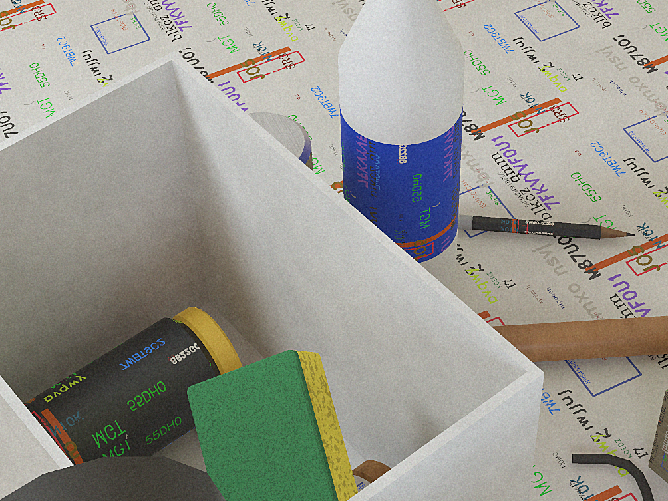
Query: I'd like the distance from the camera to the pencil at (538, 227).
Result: 101.9 cm
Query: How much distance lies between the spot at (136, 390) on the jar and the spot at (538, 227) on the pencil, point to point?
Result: 31.8 cm
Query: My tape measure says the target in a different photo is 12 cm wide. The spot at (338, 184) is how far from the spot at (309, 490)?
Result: 37.5 cm
